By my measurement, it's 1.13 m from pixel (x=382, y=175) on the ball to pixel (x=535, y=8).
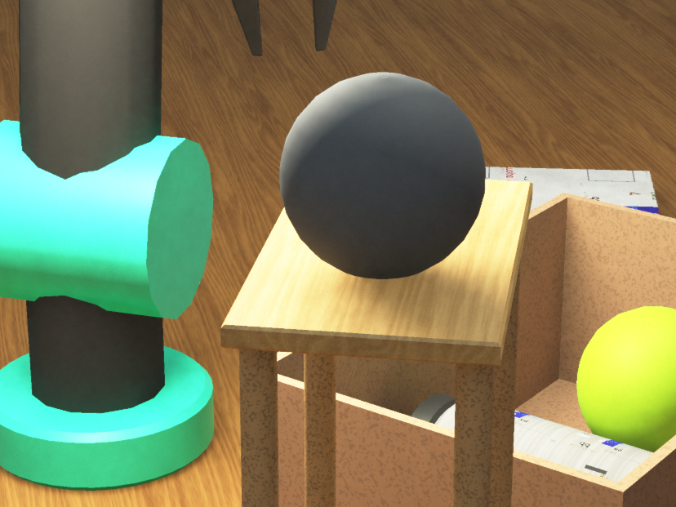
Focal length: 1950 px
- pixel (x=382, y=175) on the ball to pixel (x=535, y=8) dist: 1.13 m
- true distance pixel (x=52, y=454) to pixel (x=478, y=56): 0.7 m
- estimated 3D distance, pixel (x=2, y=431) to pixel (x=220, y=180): 0.38 m
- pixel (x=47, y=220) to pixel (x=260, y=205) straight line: 0.36 m
